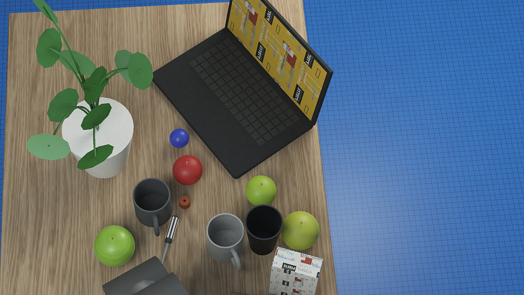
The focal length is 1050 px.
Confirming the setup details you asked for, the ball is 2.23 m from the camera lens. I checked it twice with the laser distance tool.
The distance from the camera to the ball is 2.23 m.
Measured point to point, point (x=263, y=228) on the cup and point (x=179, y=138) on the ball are 0.27 m apart.
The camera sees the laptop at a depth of 2.32 m.
